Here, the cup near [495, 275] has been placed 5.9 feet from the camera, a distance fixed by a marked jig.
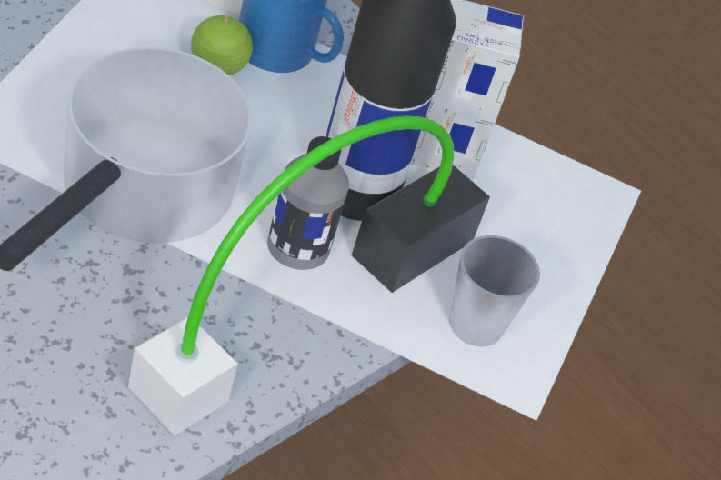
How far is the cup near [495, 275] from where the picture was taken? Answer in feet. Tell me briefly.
Depth: 5.9 feet.
